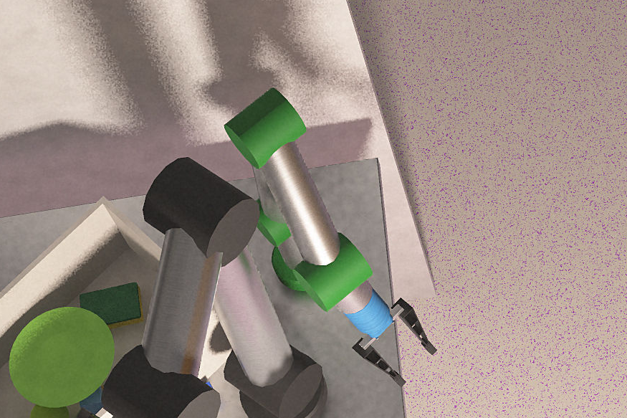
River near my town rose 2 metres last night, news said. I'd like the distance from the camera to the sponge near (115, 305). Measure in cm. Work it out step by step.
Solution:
Actual size ≈ 8.8 cm
Endpoints: (92, 312), (141, 301)
Size in pixels = √((141 − 92)² + (312 − 301)²) = 50 px
Focal length ≈ 1830 px
Depth = focal length × actual size ÷ size in pixels = 1830 × 8.8 ÷ 50 = 322.1 cm
